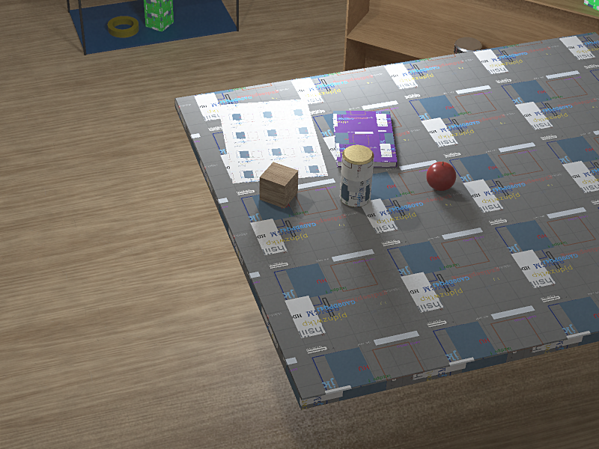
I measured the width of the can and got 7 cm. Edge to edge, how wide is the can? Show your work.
Real size = 7.0 cm, as given
Answer: 7.0 cm
